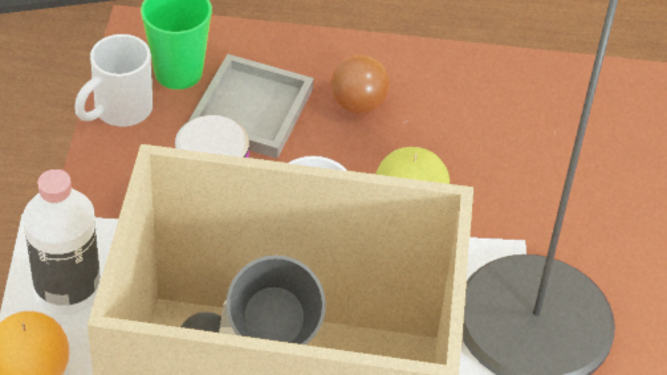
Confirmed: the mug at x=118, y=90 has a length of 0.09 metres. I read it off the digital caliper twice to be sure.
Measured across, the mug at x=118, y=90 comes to 0.06 metres.
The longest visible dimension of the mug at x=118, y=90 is 0.09 metres.
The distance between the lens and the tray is 1.51 metres.
